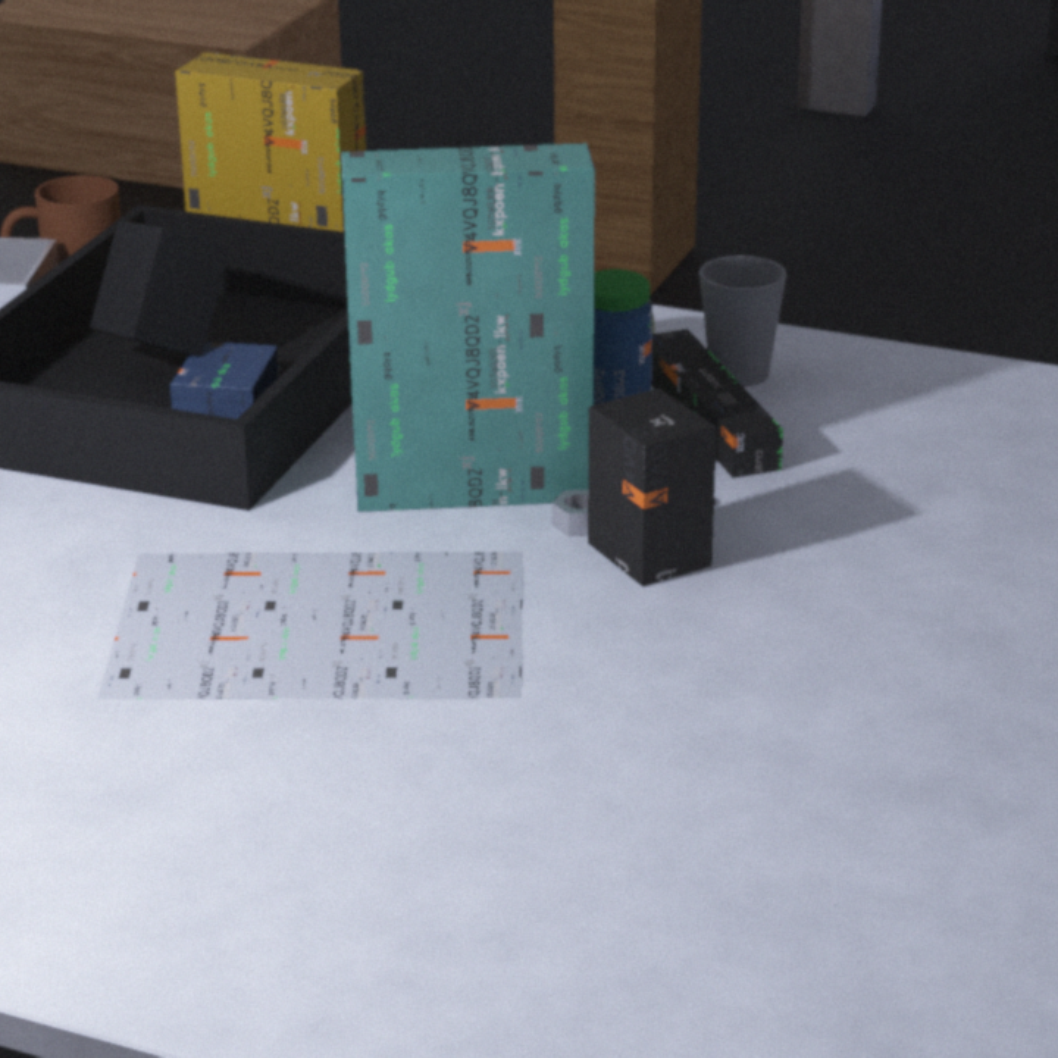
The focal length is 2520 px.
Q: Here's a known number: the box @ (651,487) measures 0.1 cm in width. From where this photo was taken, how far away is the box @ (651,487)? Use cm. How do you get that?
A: 0.1 cm can't be right, so I'll go by the picture.
Real size ≈ 9.7 cm
Edge pixels: (588, 487), (713, 487)
Apparent size = 713 − 588 = 125 px
Depth = focal length × real size ÷ apparent size = 2520 × 9.7 ÷ 125 = 195.6 cm
